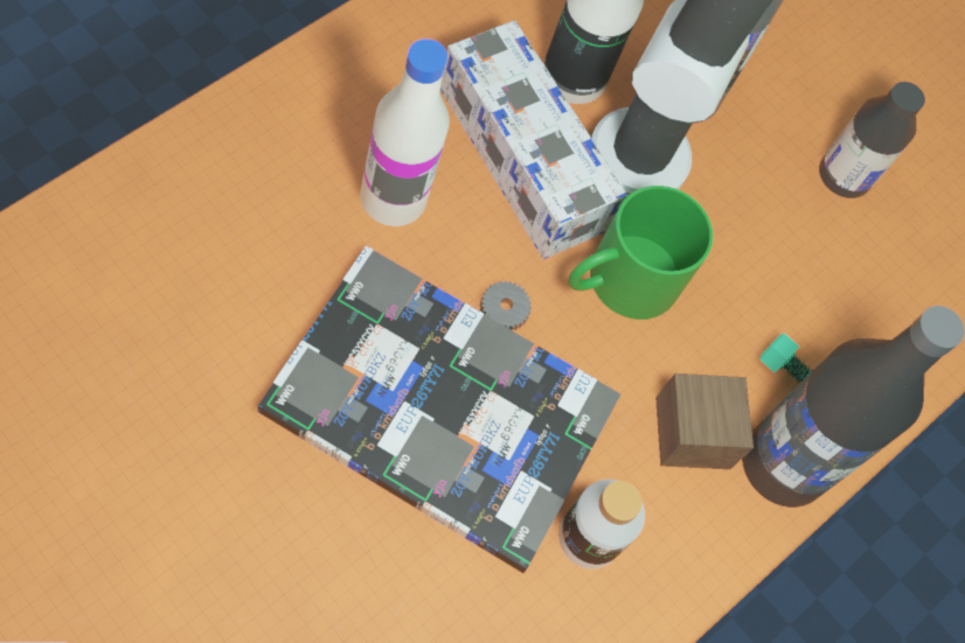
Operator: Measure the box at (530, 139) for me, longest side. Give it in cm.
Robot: 20.9 cm
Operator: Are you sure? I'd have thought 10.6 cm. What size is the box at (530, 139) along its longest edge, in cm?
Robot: 20.9 cm
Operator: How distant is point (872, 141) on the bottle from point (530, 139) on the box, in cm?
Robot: 30 cm
